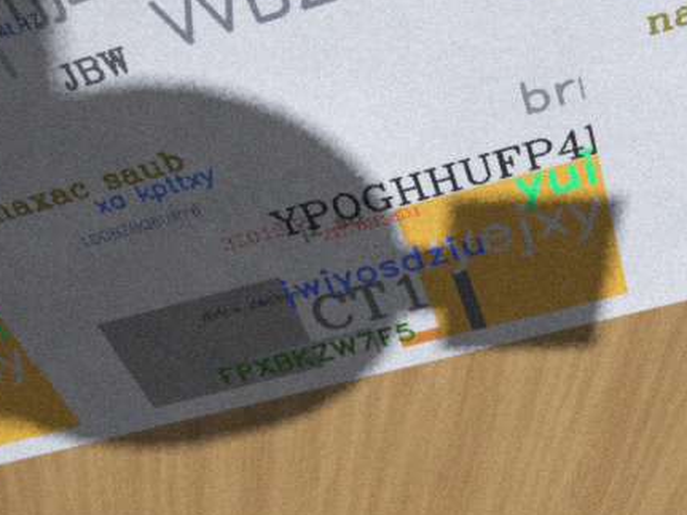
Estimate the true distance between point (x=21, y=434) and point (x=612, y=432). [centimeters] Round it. I get 11 centimetres.
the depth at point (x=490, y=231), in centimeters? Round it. The depth is 16 centimetres.
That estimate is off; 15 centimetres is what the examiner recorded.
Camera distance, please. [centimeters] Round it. From what you told me, 15 centimetres.
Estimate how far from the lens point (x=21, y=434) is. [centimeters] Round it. That's 18 centimetres.
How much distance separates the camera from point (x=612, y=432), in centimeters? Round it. That's 18 centimetres.
